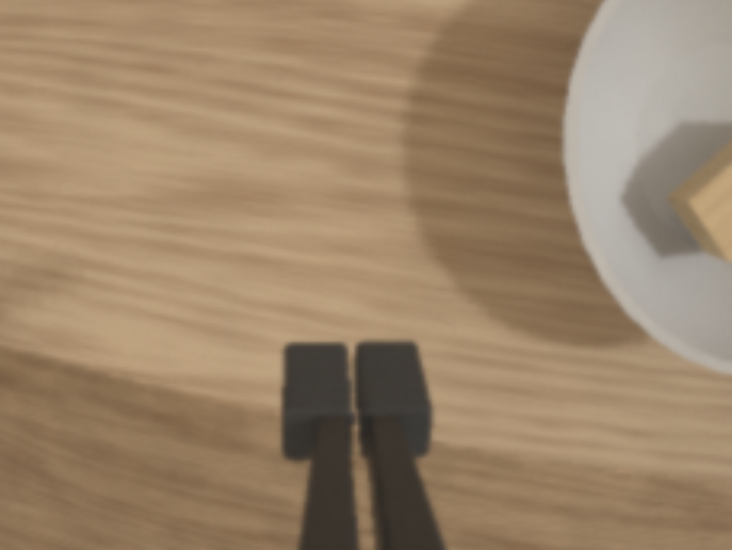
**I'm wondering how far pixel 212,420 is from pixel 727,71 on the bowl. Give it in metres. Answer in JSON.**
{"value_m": 0.866}

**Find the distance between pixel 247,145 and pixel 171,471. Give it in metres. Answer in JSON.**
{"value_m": 0.854}

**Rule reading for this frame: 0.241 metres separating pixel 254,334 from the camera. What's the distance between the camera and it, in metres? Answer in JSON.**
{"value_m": 0.241}

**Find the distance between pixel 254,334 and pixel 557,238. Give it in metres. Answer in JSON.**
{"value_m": 0.102}

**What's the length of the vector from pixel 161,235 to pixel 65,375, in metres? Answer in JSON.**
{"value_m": 0.848}

